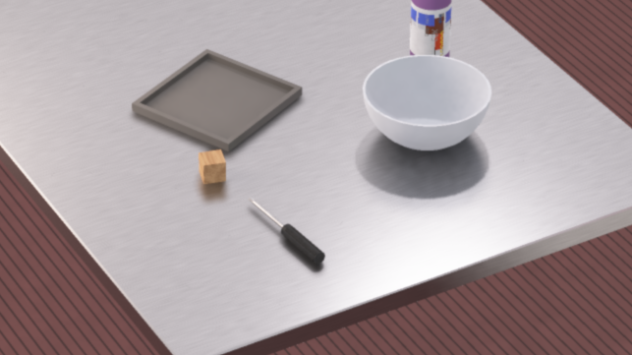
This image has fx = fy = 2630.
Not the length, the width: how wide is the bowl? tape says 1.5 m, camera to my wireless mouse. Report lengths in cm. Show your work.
Depth ~ 338.3 cm
Edge pixels: (365, 102), (488, 102)
Span in pixels = 488 - 365 = 123 px
Real span = depth * span in pixels / focal length = 338.3 * 123 / 2630 = 15.8 cm
